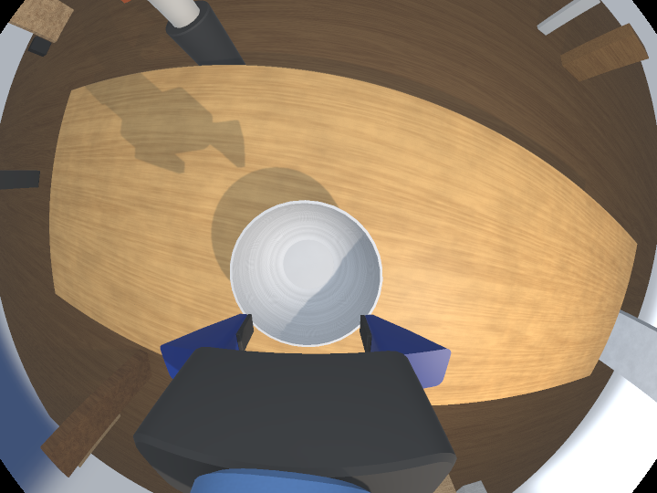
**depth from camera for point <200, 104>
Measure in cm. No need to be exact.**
29

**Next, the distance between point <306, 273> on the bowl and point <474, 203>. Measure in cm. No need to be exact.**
27

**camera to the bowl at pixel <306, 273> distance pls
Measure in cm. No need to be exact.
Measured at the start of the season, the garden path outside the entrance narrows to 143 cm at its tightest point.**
33

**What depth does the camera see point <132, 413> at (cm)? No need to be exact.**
118

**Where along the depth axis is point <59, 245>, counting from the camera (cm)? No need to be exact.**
32

